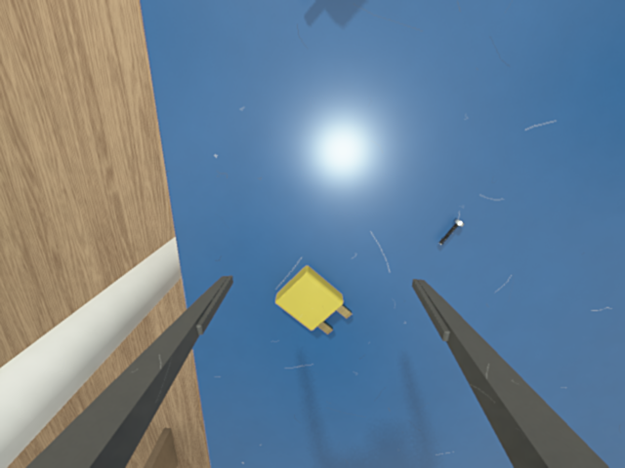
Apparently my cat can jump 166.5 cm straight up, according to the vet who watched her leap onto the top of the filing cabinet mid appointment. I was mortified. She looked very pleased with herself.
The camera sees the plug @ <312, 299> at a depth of 21.5 cm.
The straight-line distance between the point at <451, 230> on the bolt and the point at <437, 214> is 1.6 cm.
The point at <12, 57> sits 70.6 cm from the camera.
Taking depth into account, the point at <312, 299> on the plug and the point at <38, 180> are 102.1 cm apart.
